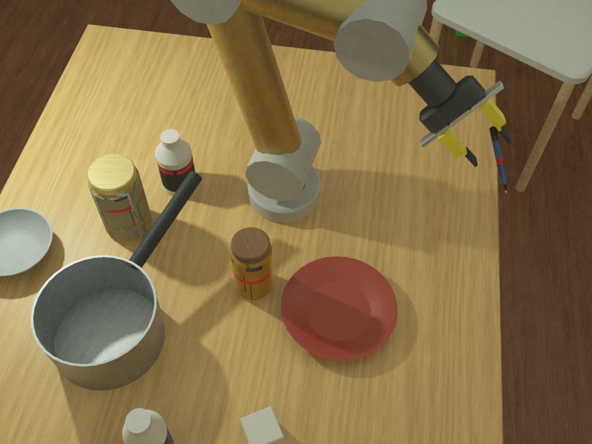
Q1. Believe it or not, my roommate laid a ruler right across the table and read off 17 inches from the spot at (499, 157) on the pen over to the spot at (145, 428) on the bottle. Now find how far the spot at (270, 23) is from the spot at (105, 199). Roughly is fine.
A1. 47 inches

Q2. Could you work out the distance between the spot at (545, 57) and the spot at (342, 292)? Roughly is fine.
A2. 28 inches

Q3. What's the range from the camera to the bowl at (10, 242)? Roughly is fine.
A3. 32 inches

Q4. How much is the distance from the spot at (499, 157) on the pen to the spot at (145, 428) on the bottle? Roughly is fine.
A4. 17 inches

